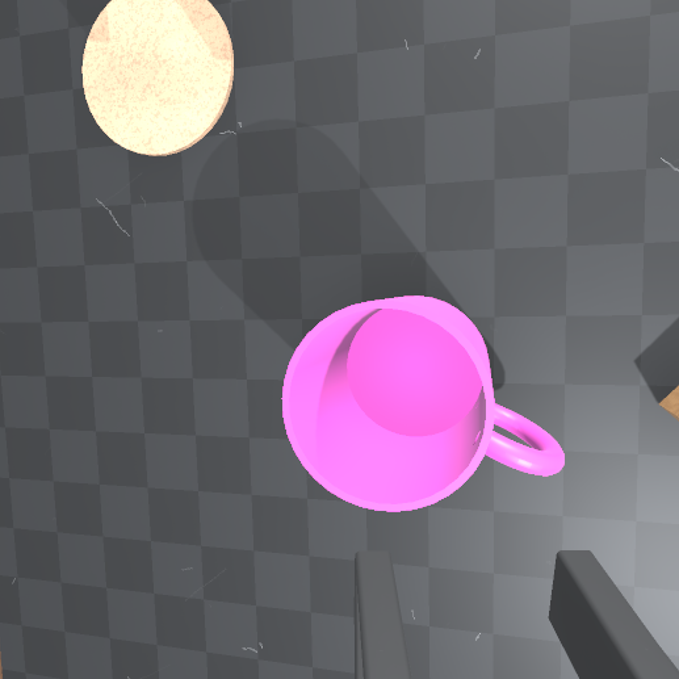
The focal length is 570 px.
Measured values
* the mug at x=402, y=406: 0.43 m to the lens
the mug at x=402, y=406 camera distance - 0.43 m
